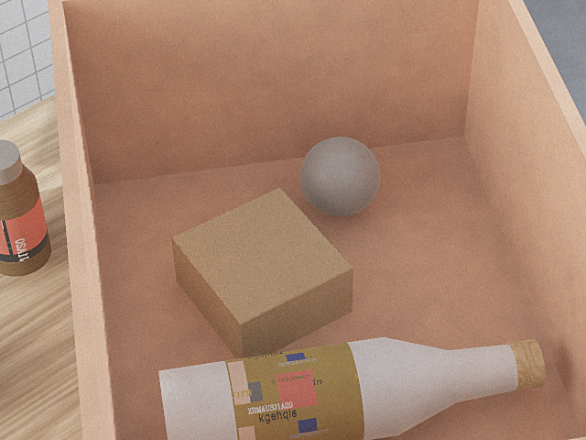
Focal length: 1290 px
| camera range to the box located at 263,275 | 32.7 inches. |
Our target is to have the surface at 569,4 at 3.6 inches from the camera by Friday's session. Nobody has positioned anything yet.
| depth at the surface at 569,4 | 91 inches. |
